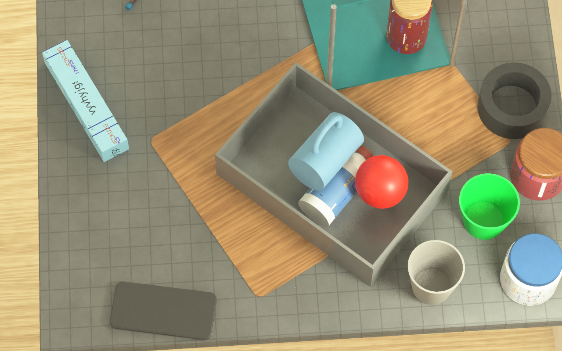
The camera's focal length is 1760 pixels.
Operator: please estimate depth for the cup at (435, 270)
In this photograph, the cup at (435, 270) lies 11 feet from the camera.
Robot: 11 feet.
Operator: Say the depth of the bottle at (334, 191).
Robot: Roughly 11 feet.
